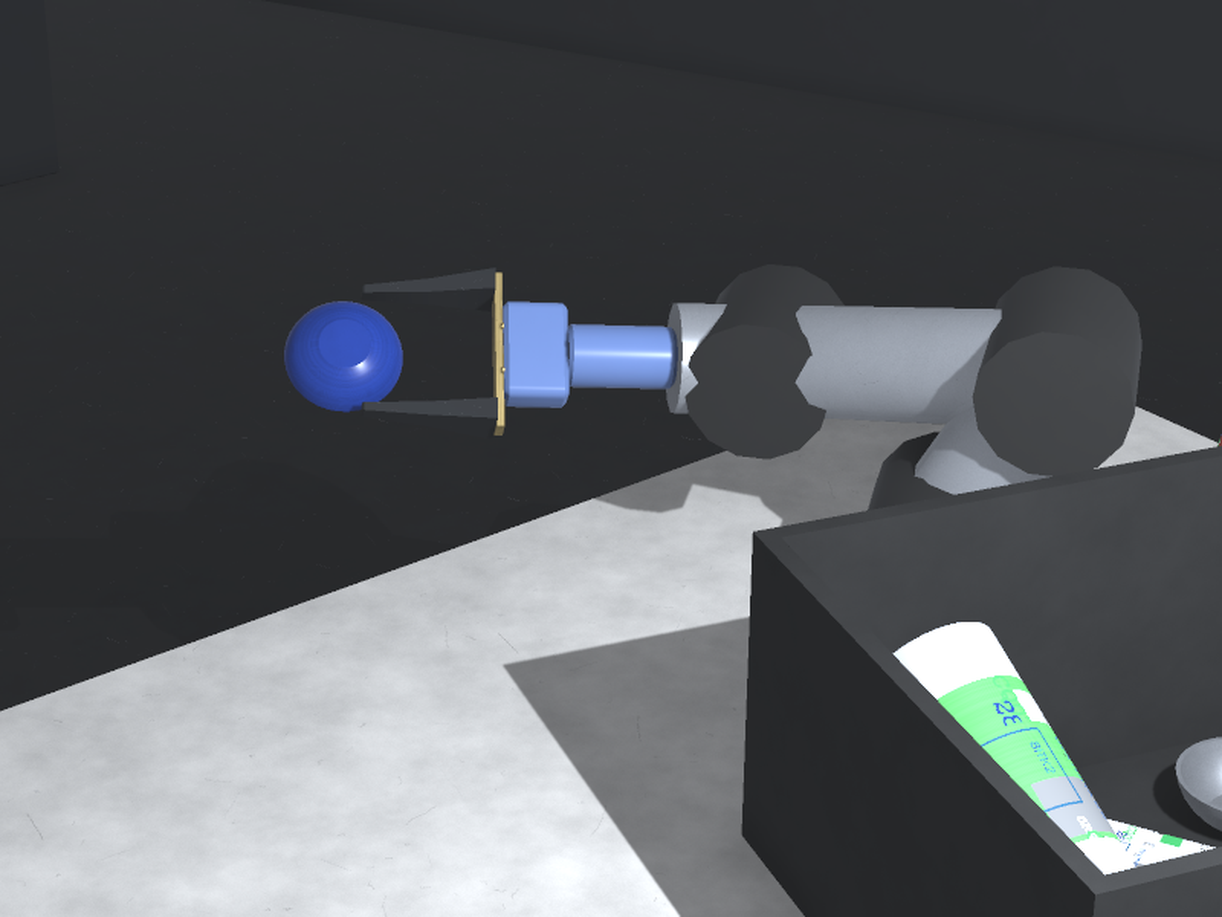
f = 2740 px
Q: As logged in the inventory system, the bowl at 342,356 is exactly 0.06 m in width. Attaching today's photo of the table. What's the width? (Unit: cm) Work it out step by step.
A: Actual size = 6.0 cm, as given
No estimate is needed, so the answer is 6.0 cm.
